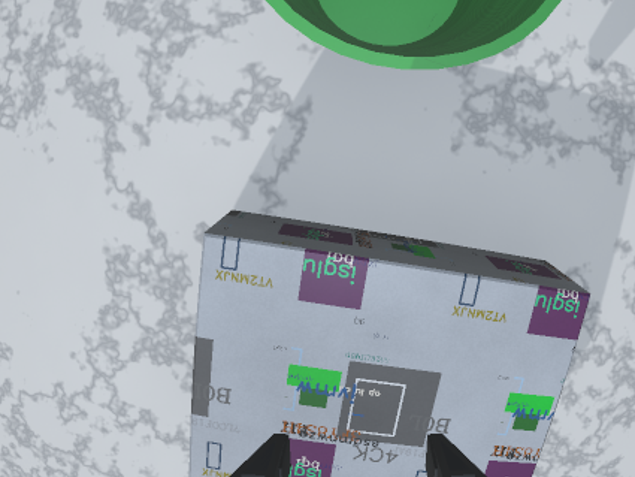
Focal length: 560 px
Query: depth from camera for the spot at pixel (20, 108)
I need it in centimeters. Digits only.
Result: 20.1
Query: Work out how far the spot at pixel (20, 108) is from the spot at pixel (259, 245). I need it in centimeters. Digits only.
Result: 12.4
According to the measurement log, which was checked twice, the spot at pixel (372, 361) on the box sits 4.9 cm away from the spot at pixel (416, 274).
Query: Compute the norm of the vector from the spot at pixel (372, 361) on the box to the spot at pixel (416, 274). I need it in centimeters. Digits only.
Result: 4.9
